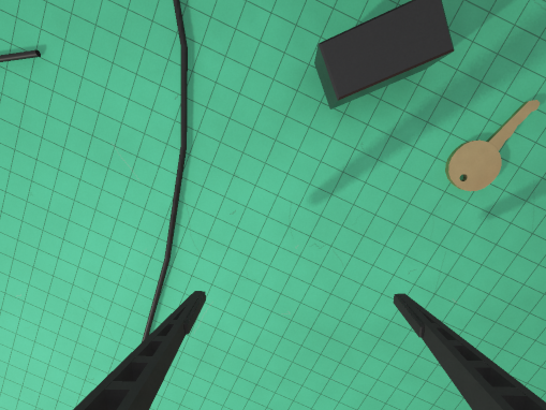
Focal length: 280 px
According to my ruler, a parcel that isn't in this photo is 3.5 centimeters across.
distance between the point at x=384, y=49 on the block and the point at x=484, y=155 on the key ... 8.3 centimeters
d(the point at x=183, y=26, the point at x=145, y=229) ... 11.9 centimeters
